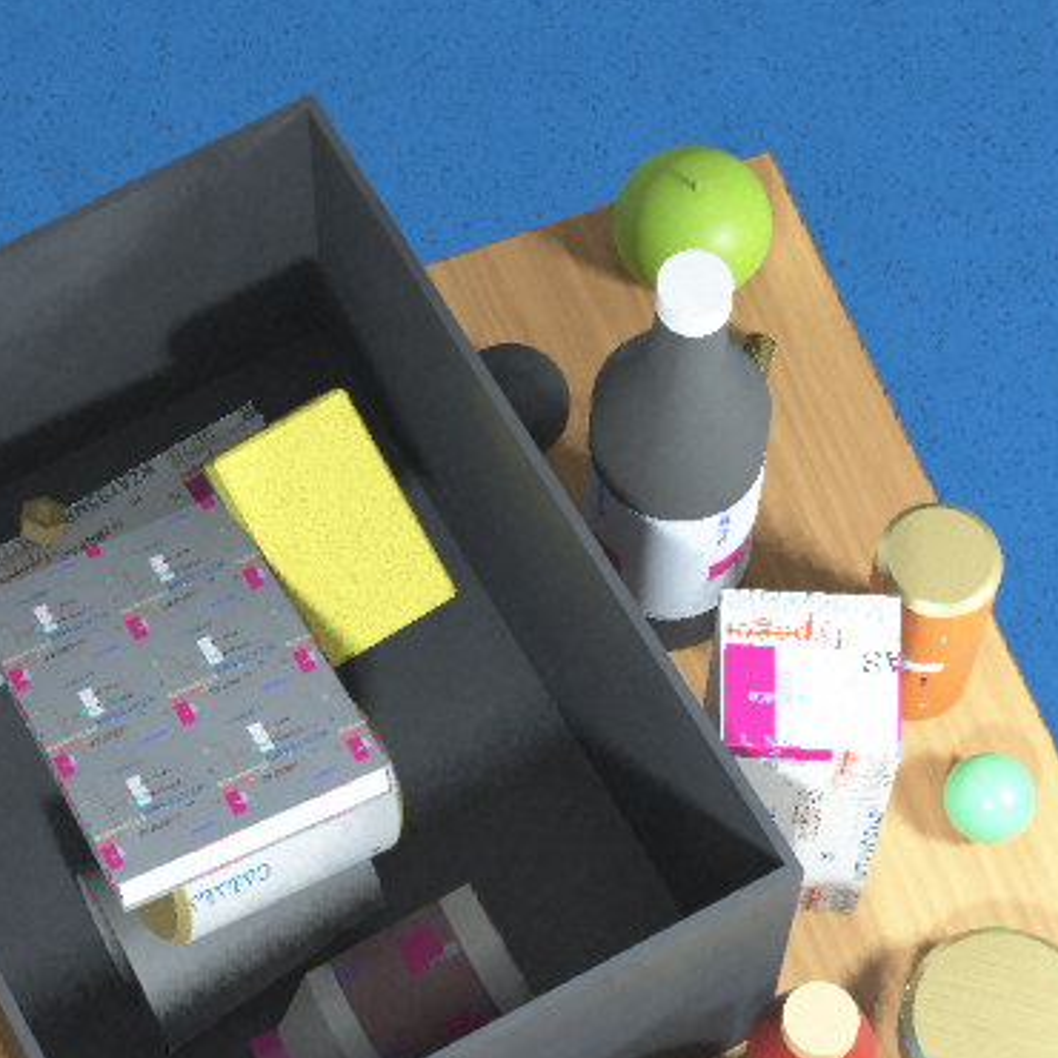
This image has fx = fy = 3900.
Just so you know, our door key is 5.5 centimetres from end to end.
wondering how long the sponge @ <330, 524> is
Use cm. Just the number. 10
